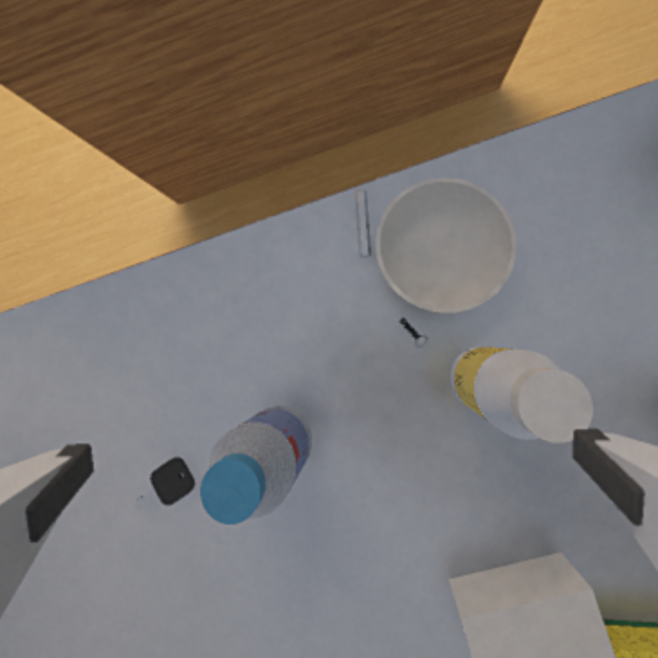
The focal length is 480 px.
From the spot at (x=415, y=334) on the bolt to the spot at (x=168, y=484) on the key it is 210 mm.
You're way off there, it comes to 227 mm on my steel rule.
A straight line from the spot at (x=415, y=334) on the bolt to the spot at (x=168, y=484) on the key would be 227 mm long.
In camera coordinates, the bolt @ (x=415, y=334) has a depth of 379 mm.
